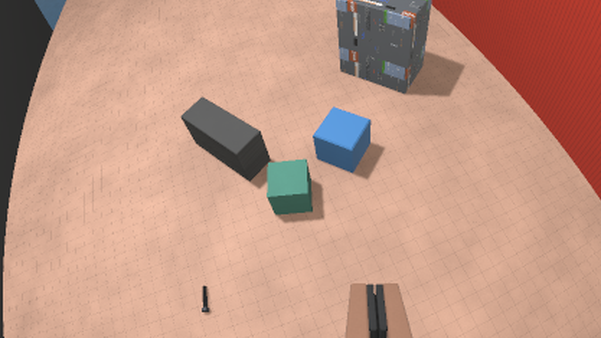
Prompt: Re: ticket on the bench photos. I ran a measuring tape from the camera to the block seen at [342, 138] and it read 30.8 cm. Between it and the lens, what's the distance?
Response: 30.8 cm

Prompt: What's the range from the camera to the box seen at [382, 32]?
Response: 32.8 cm

